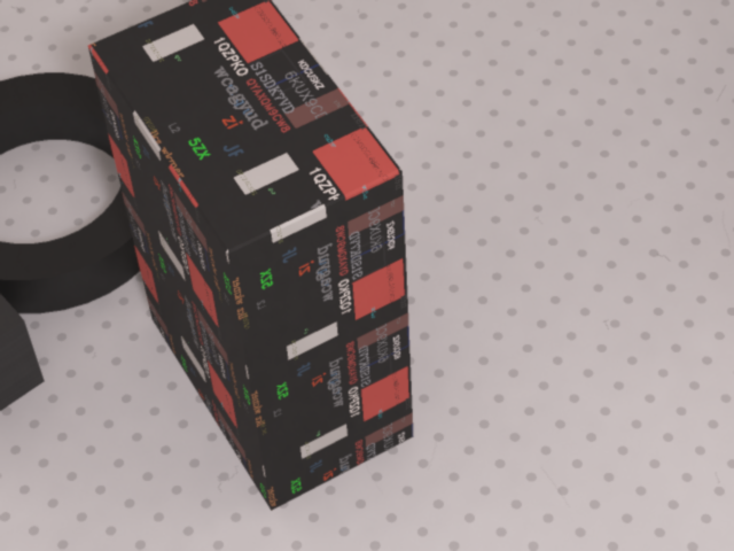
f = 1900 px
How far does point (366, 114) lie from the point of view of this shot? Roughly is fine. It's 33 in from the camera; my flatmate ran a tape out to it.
33 in
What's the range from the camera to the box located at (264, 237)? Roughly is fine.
23 in
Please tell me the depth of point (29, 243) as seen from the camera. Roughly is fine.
30 in
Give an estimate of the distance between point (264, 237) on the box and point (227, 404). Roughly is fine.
5 in
